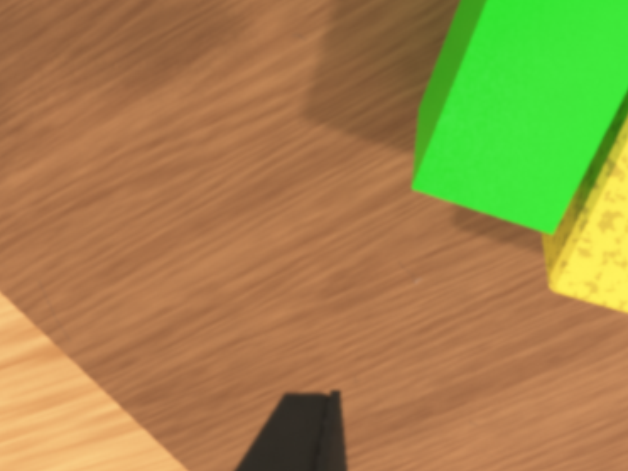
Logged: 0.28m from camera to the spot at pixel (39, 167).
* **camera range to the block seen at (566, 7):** 0.19m.
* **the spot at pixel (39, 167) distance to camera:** 0.28m.
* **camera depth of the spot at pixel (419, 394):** 0.31m.
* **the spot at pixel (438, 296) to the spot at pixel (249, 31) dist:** 0.1m.
